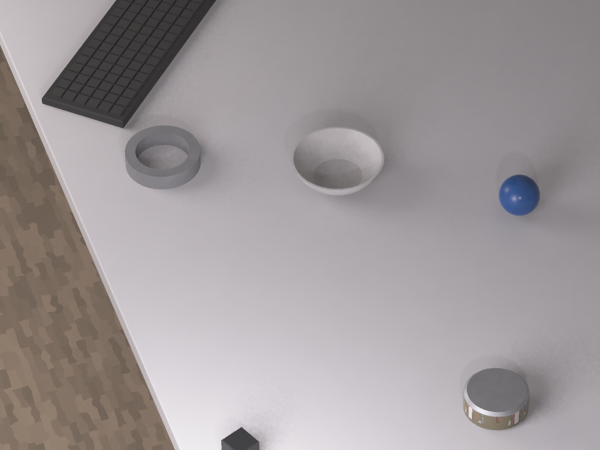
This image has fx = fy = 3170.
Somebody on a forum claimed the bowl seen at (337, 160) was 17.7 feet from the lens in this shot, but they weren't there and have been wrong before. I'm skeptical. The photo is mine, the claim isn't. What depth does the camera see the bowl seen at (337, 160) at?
Maybe 14.6 feet.
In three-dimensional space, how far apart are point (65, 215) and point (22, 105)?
Roughly 1 foot in a straight line.
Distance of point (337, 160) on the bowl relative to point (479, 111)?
approx 0.7 feet
